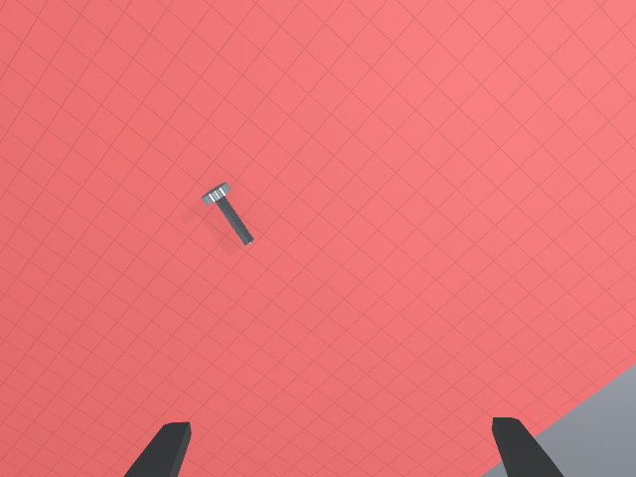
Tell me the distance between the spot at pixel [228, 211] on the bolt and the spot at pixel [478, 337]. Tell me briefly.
approx 126 millimeters
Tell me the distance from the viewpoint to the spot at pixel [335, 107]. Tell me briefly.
Around 205 millimeters.
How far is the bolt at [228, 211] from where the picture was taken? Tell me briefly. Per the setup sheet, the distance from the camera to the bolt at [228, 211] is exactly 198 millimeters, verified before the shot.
Depth: 198 millimeters.
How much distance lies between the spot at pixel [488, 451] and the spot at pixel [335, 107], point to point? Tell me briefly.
It comes to 171 millimeters.
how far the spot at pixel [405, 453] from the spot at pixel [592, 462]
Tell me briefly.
I get 87 millimeters.
